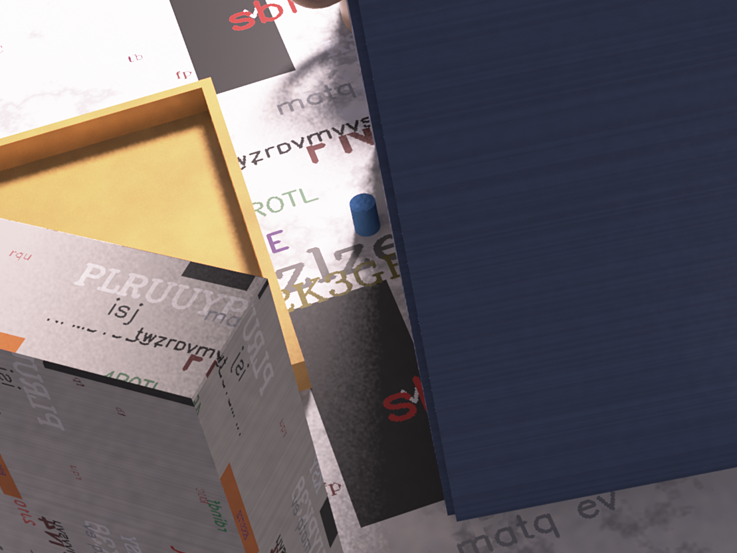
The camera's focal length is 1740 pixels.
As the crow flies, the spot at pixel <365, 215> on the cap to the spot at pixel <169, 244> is 110 mm.
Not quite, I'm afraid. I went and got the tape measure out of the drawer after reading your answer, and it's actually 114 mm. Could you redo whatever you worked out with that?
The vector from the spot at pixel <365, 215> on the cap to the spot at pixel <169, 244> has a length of 114 mm.
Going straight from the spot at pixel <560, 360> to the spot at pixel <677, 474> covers 110 mm.
